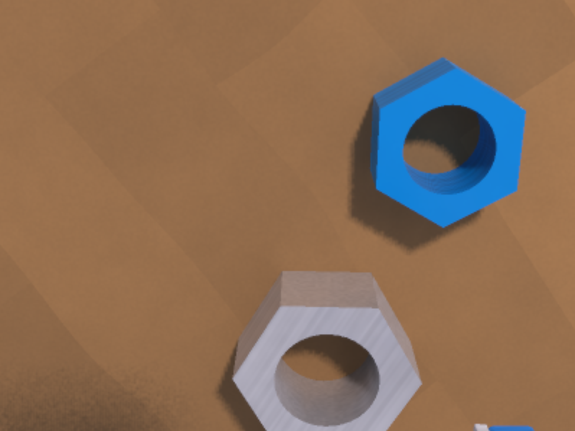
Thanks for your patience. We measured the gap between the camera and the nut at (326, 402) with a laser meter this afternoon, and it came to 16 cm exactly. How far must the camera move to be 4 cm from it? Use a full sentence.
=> That comes to 12 cm.
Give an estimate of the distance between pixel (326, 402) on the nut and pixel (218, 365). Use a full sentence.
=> Between pixel (326, 402) on the nut and pixel (218, 365), the distance is 2.5 cm.
